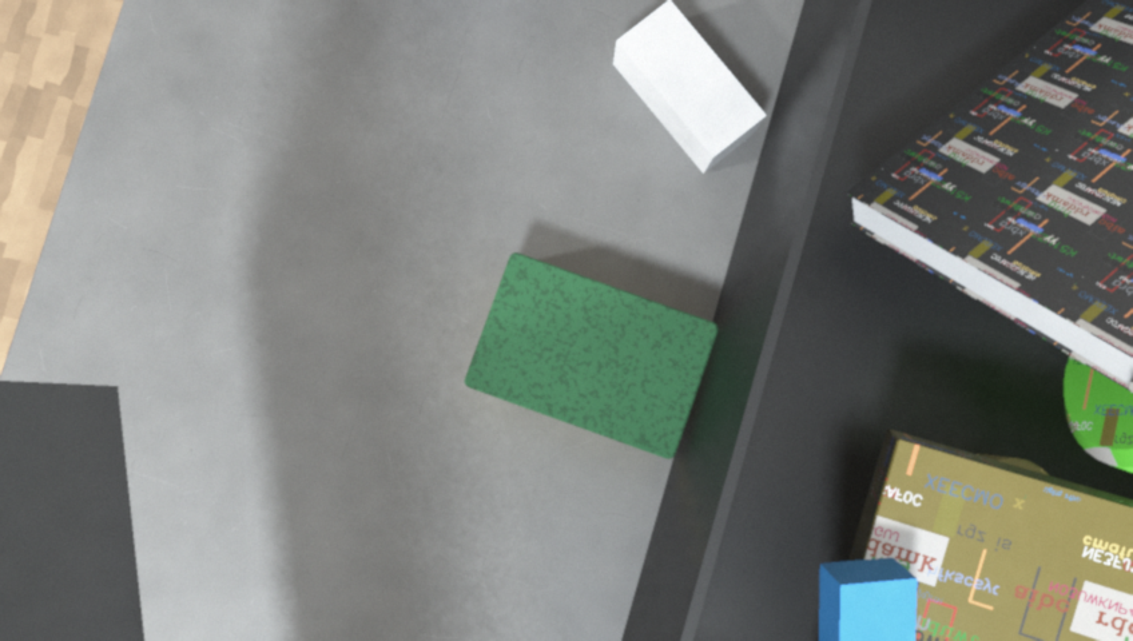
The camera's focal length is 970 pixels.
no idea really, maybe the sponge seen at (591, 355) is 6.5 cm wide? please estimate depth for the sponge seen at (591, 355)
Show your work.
Real size ≈ 7.2 cm
Opposite edges: (567, 422), (616, 287)
Size in the image = √((616 − 567)² + (422 − 287)²) = 144 px
Distance from the camera = focal length × real size ÷ size in the image = 970 × 7.2 ÷ 144 = 48.5 cm
